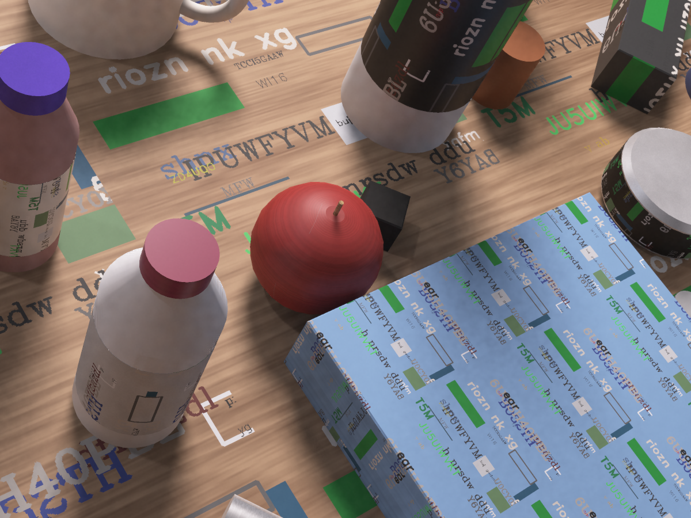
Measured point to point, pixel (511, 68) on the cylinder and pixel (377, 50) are 10.4 cm apart.
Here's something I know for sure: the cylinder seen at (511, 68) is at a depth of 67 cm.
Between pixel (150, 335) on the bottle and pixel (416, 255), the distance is 22.2 cm.
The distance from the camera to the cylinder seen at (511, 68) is 67 cm.
